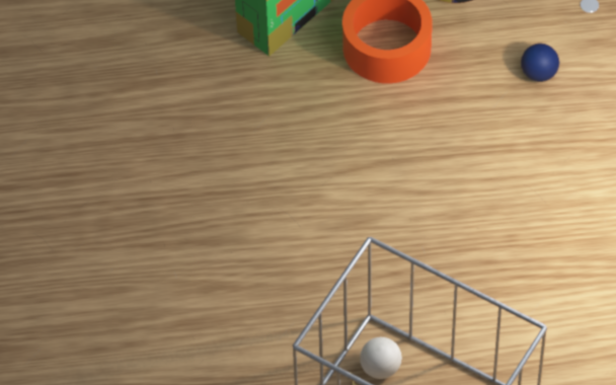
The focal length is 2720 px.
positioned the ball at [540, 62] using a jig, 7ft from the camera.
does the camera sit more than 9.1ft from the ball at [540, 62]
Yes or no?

No

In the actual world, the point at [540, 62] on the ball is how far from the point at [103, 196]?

1.2ft

